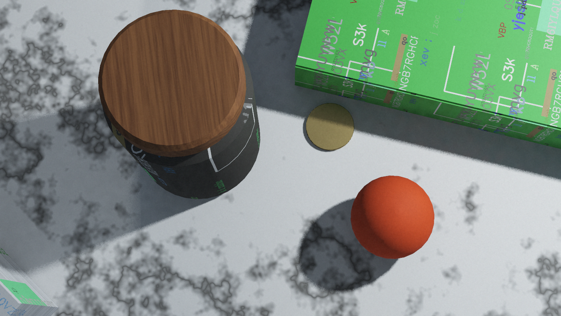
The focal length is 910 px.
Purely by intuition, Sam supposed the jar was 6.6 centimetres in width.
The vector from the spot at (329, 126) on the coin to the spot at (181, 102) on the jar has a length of 13.1 centimetres.
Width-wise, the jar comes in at 6.1 centimetres.
